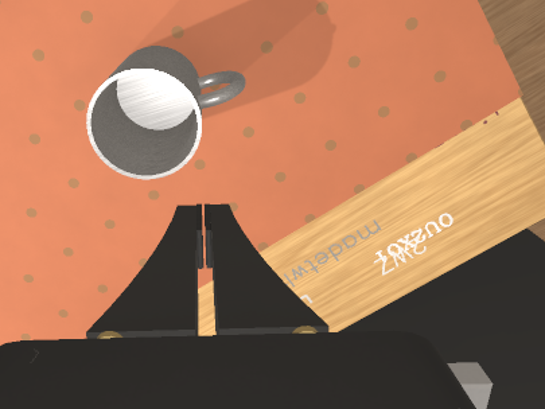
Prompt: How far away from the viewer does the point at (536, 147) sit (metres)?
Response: 0.488

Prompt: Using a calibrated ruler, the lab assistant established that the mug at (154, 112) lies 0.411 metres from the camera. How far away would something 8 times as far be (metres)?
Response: 3.288

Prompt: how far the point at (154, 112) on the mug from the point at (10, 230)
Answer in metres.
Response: 0.196

